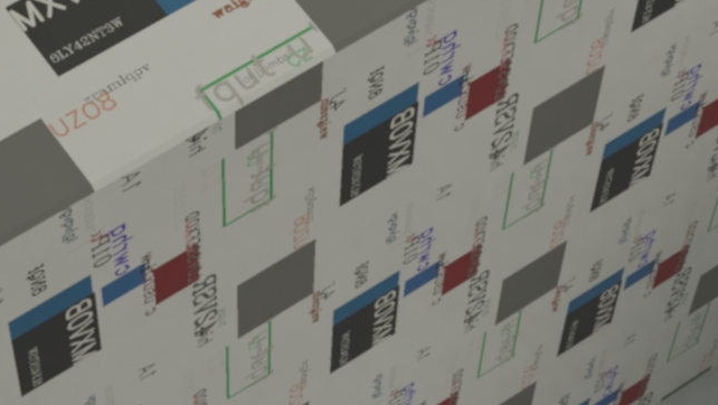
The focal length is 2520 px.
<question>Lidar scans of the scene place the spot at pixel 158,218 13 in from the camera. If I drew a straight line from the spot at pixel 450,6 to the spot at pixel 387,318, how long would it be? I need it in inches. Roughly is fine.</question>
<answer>3 in</answer>
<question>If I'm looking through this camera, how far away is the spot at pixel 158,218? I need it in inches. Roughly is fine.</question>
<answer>13 in</answer>
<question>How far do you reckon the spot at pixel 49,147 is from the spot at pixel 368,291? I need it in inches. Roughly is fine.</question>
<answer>3 in</answer>
